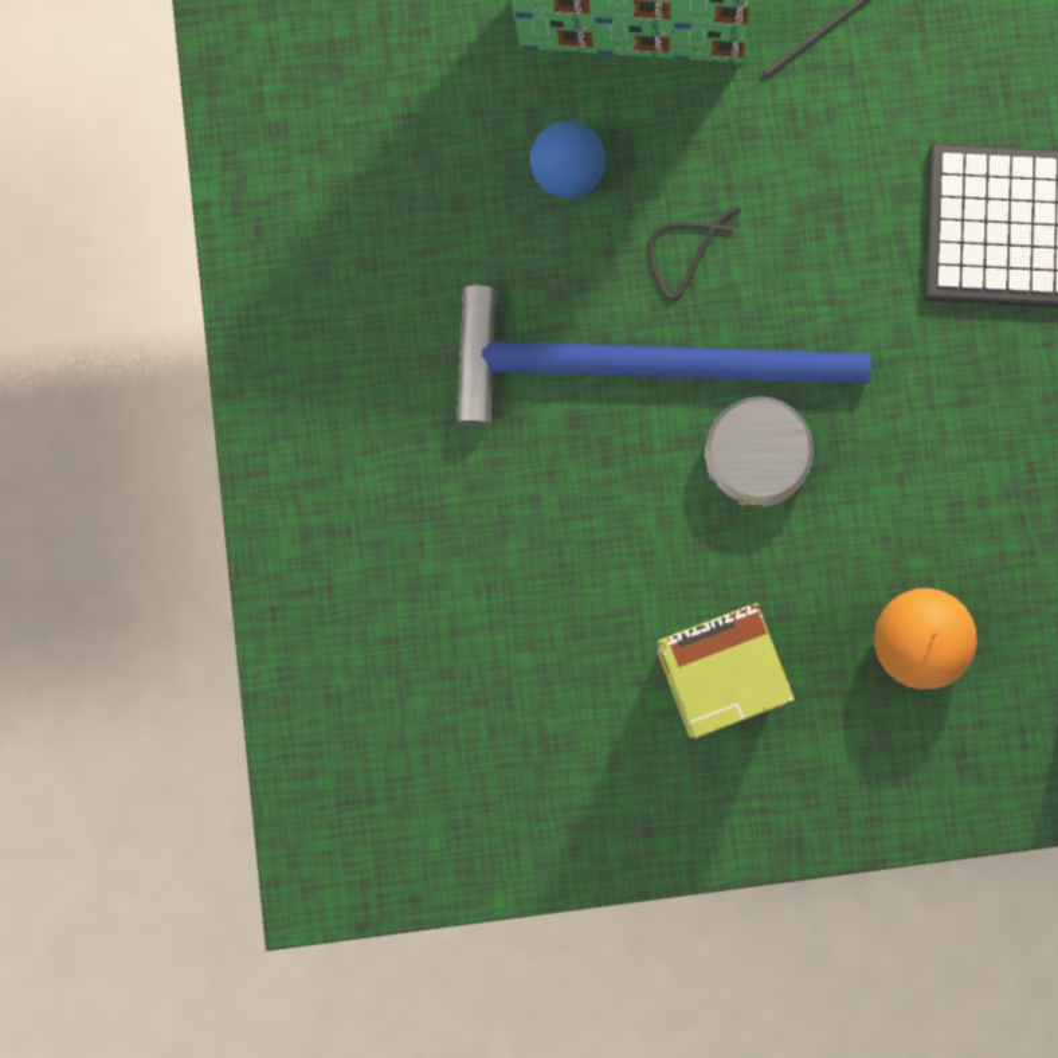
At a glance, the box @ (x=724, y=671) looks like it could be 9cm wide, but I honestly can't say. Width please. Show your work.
Distance ≈ 109.1 cm
Edge pixels: (671, 691), (774, 651)
Apparent size = √((774 - 671)² + (691 - 651)²) = 110 px
Focal length ≈ 1620 px
Physical size = distance · apparent size / focal length = 109.1 · 110 / 1620 = 7.4 cm
